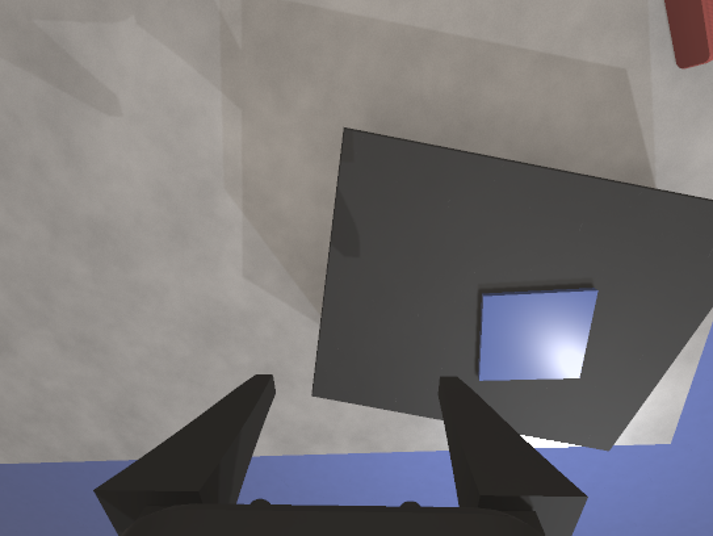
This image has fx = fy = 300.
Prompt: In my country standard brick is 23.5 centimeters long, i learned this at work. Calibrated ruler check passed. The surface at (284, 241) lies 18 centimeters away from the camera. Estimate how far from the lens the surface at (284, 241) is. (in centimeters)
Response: 18 centimeters

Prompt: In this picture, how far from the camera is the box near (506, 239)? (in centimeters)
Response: 10.8 centimeters

